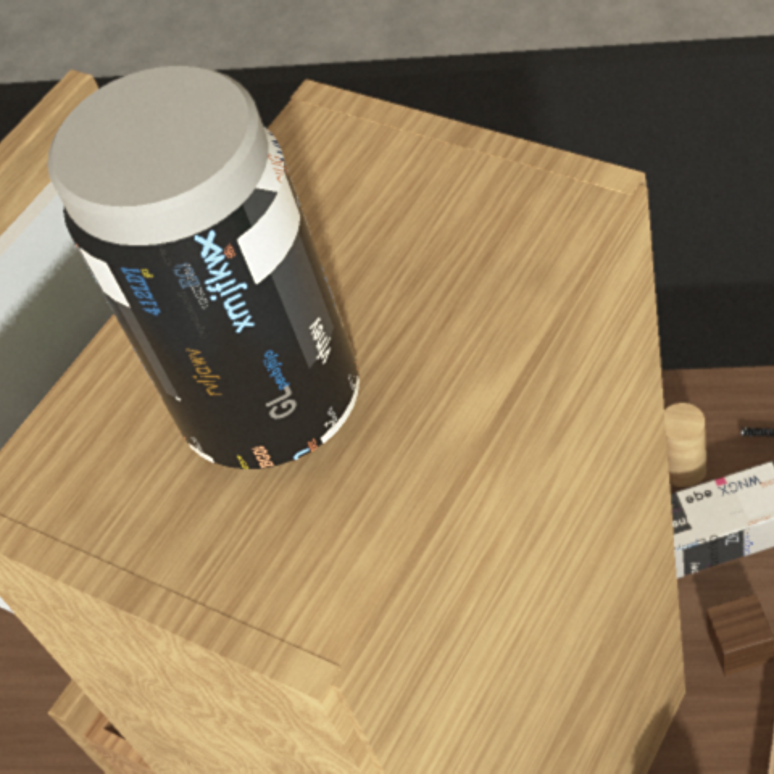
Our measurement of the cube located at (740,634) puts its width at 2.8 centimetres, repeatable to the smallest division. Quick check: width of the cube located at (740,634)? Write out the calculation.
True size ≈ 2.8 cm, as given
There's nothing to calculate: the width is 2.8 cm.
